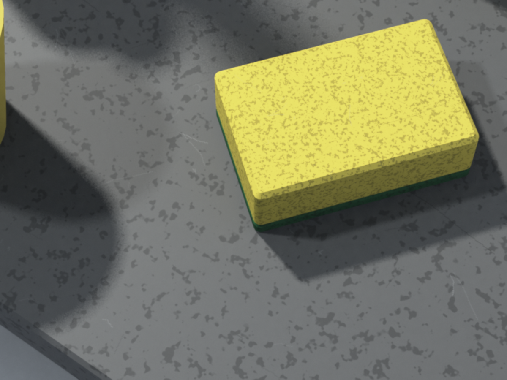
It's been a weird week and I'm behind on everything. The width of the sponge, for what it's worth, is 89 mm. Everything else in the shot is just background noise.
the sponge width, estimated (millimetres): 89
